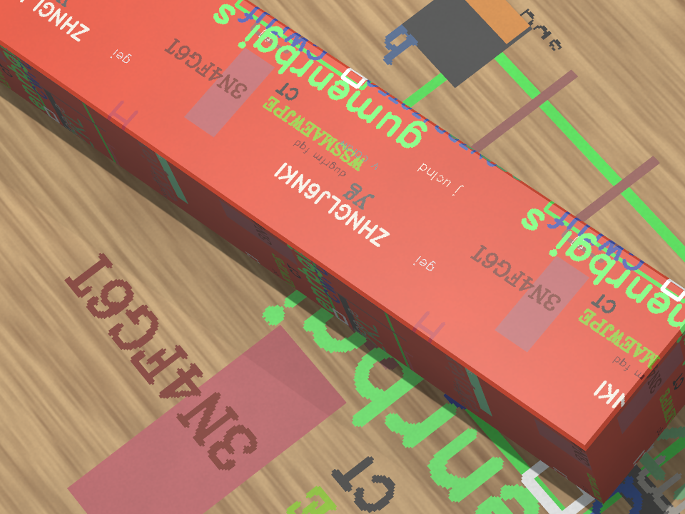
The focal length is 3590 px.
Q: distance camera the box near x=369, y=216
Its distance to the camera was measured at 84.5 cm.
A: You said it's 84.5 cm.
